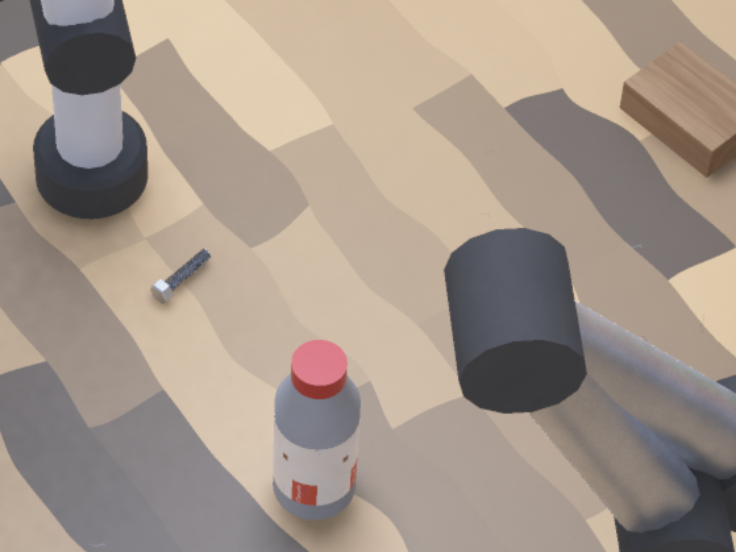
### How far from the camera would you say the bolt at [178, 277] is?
Somewhere near 1.63 m.

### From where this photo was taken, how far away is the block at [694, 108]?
Roughly 1.7 m.

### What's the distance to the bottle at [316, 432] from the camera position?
Depth: 1.48 m.

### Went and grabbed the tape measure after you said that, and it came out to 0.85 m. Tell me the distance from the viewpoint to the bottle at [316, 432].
Using the given value, 0.85 m.

